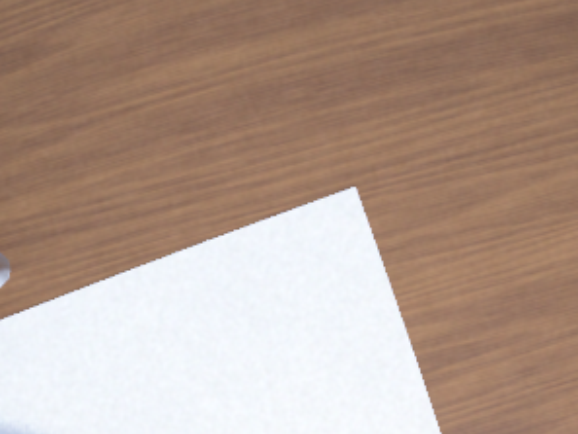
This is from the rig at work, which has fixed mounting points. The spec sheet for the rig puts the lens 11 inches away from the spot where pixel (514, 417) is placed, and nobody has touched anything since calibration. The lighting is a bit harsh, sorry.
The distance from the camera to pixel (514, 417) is 11 inches.
